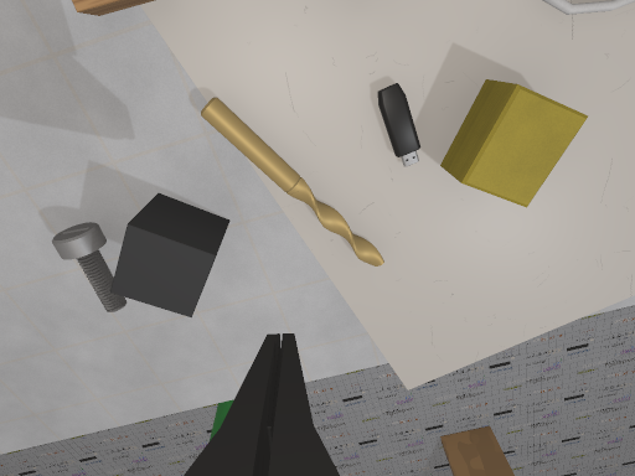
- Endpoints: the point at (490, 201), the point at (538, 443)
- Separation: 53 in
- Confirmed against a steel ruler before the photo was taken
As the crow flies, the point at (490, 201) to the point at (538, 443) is 53 in.
